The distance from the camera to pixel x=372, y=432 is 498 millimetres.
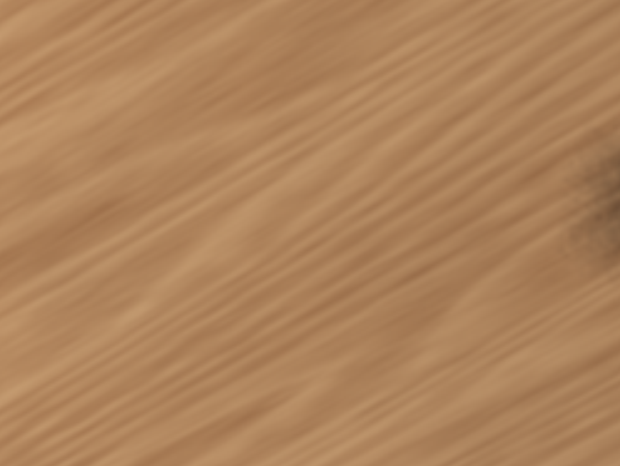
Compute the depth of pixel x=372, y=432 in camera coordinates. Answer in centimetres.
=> It's 49.8 centimetres away.
